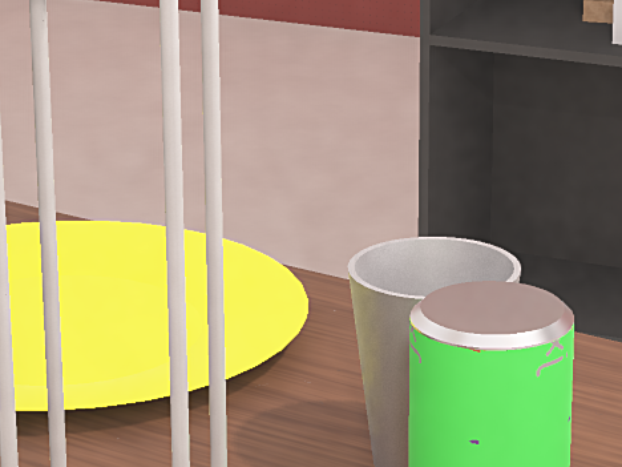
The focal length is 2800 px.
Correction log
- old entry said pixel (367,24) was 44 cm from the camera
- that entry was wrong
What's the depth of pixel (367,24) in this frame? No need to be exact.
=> 452 cm
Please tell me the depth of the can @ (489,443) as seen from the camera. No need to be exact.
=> 112 cm
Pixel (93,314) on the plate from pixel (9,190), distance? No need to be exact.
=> 240 cm
